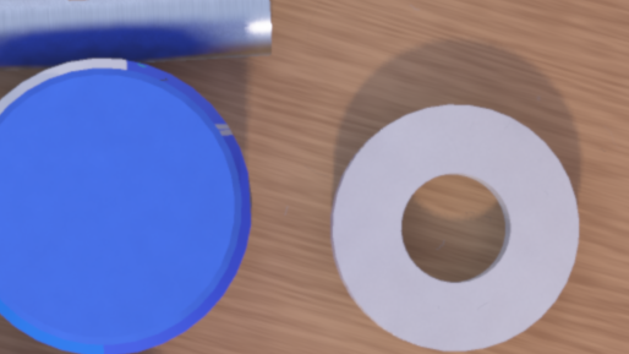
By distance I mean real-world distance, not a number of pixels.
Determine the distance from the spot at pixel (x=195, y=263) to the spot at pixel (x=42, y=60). About 11 cm.
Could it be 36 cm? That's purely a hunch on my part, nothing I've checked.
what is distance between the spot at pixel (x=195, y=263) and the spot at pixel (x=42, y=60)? About 11 cm.
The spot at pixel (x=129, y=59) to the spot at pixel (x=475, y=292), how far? About 12 cm.
